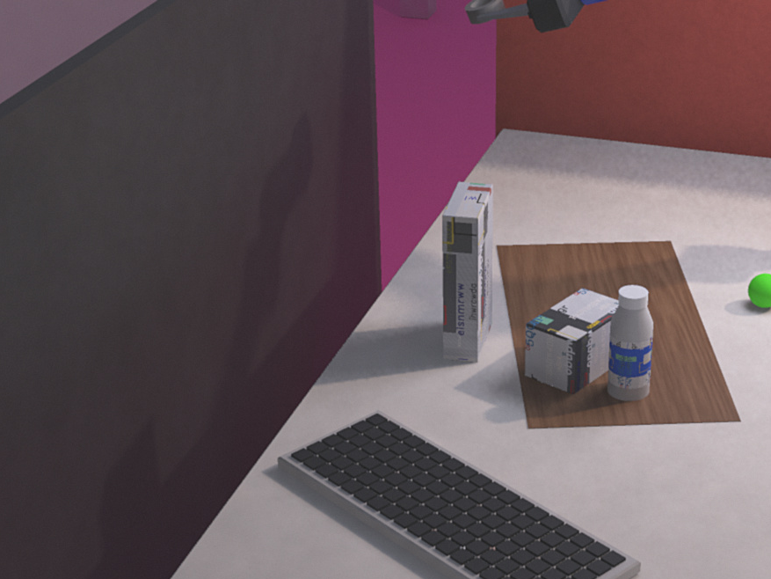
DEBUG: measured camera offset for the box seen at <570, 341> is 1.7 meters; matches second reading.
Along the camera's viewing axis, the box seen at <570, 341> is 1.7 meters out.
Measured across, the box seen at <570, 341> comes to 0.09 meters.
